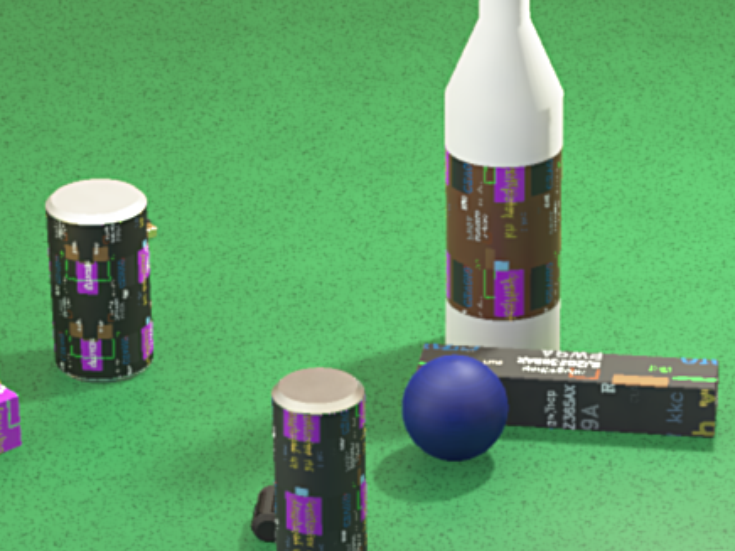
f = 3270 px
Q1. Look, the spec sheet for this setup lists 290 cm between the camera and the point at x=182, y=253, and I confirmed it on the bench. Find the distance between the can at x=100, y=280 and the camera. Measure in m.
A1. 2.63 m.

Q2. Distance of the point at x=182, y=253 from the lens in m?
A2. 2.9 m.

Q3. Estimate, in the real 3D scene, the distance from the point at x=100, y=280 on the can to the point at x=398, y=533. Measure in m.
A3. 0.35 m.

